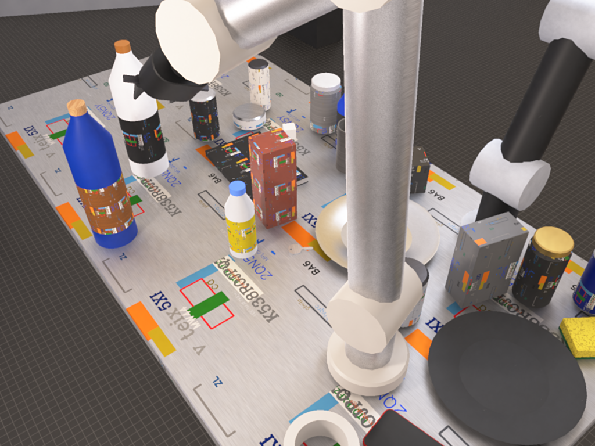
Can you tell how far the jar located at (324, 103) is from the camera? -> 138 centimetres.
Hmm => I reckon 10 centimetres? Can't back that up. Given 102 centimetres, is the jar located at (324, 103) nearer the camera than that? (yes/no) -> No.
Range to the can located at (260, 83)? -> 147 centimetres.
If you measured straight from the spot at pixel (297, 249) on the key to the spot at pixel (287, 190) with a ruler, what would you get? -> 12 centimetres.
